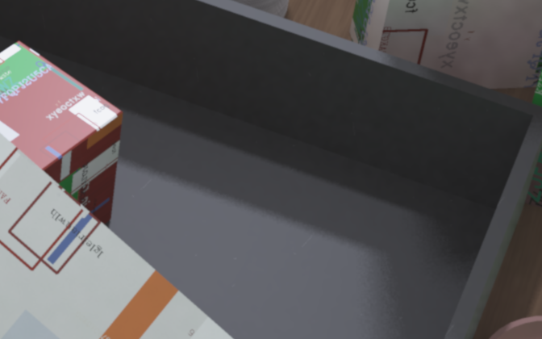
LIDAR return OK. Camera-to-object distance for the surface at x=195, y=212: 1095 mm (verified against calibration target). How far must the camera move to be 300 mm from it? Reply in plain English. Going by the figure you gave, it's 795 mm.
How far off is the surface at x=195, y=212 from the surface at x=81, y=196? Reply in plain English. Measured point to point, the surface at x=81, y=196 and the surface at x=195, y=212 are 75 mm apart.
